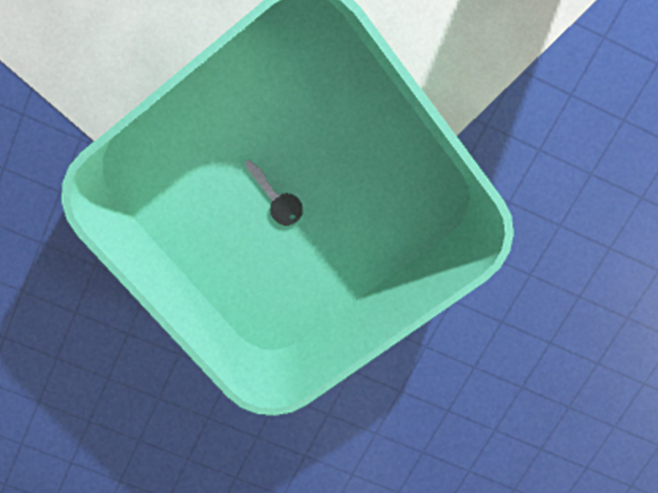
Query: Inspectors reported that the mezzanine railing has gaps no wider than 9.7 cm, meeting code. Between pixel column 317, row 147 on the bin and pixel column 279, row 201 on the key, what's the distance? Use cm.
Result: Around 4.4 cm, point to point.
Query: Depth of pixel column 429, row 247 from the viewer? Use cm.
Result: 46.1 cm or so.
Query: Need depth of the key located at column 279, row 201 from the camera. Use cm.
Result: That's 43.8 cm.
